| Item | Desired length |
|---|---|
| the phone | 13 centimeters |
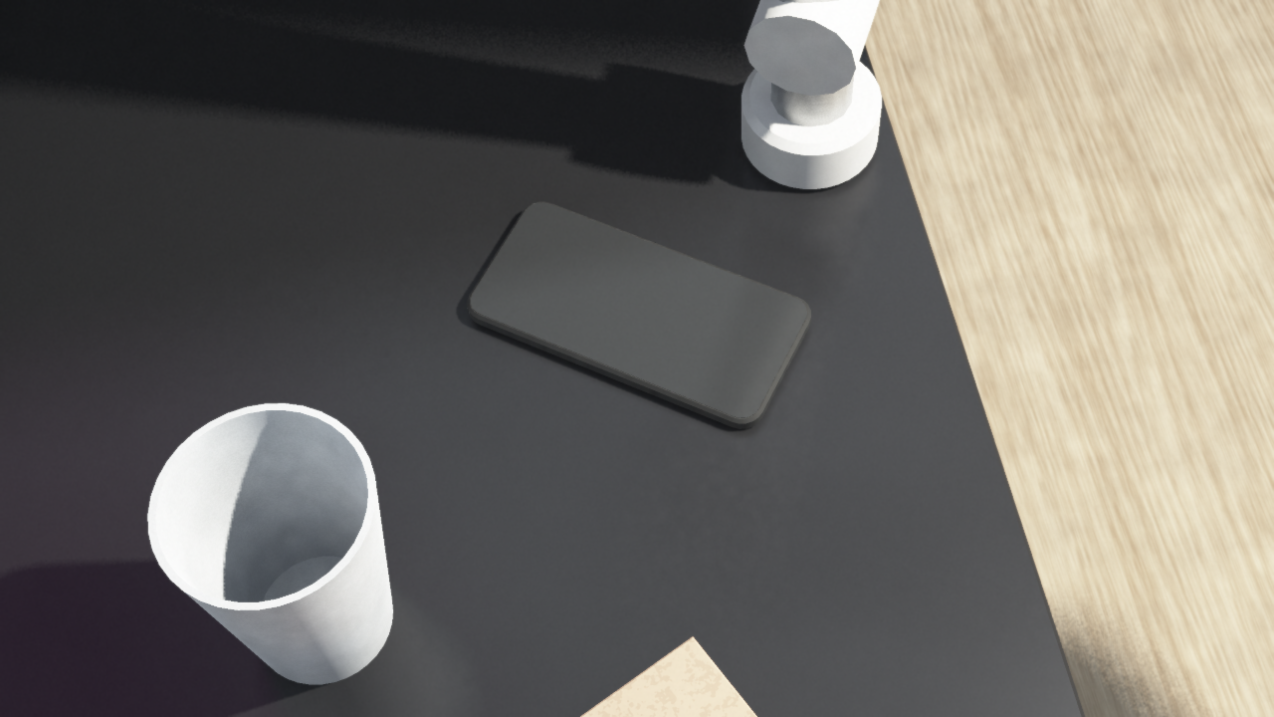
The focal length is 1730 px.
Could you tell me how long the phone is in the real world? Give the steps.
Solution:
Depth ~ 81.4 cm
Edge pixels: (497, 253), (785, 370)
Size in pixels = sqrt((785 - 497)**2 + (370 - 253)**2) = 311 px
Actual size = depth * size in pixels / focal length = 81.4 * 311 / 1730 = 14.6 cm
